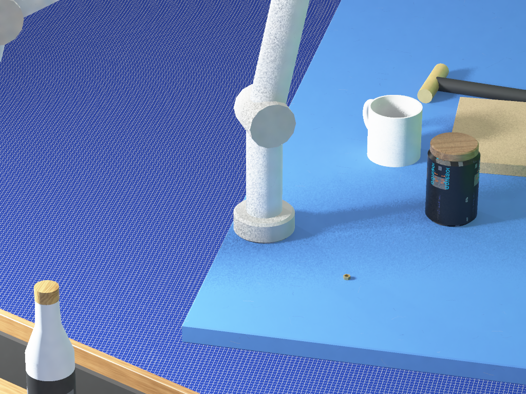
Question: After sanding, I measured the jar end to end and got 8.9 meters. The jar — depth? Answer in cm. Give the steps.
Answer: 8.9 meters can't be right, so I'll go by the picture.
Real size: about 14.5 cm
Edge pixels: (450, 226), (454, 132)
Size in the image = sqrt((454 - 450)^2 + (226 - 132)^2) = 94 px
Focal length: about 2220 px
Depth = focal length * real size / size in the image = 2220 * 14.5 / 94 = 342.4 cm
